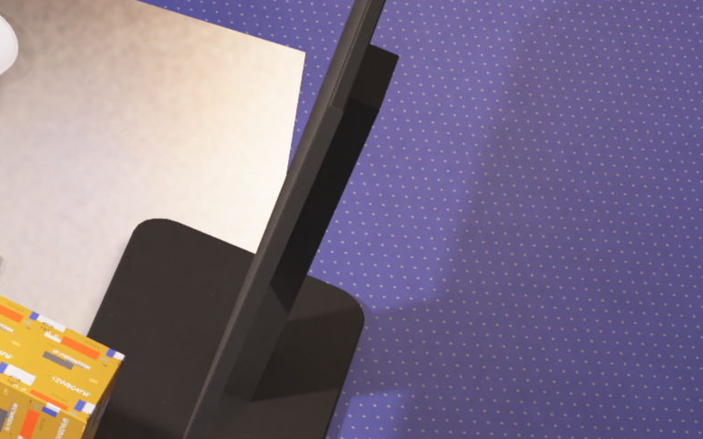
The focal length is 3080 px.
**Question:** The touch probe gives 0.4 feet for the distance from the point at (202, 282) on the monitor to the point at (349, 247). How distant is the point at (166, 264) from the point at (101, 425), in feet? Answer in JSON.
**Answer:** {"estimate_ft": 0.5}

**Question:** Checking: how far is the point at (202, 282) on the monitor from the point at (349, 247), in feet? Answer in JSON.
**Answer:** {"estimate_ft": 0.4}

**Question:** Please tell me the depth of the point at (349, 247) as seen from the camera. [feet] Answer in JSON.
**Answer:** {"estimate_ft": 6.5}

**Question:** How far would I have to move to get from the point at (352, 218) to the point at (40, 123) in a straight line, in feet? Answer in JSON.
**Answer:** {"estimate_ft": 0.7}

